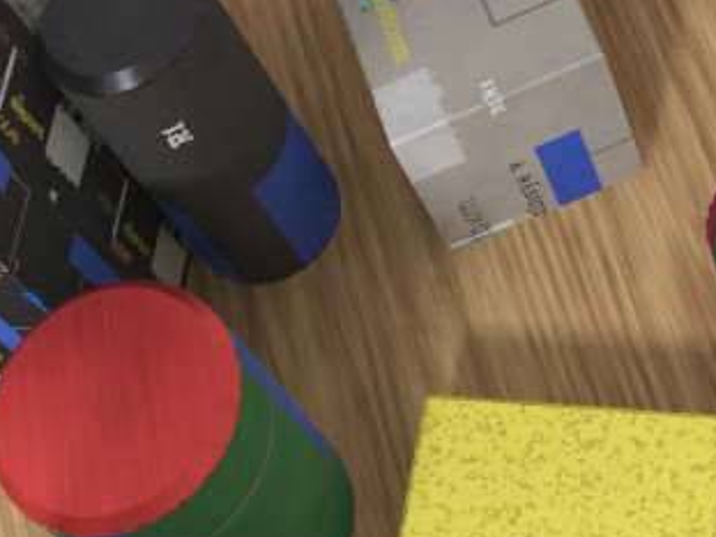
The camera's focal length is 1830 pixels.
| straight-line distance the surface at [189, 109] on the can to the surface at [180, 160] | 2.3 cm. |
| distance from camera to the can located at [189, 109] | 52.6 cm. |
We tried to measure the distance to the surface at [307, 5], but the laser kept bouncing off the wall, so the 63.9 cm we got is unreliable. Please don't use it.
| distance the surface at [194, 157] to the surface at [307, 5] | 14.3 cm. |
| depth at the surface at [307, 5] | 66.9 cm. |
